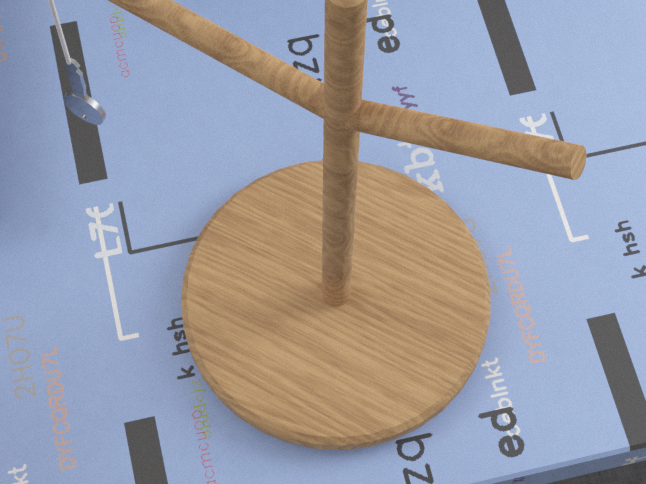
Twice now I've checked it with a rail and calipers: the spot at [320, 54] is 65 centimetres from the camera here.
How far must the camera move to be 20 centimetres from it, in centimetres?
45 centimetres
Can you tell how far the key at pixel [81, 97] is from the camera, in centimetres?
about 54.6 centimetres
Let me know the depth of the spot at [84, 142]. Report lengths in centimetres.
about 63 centimetres
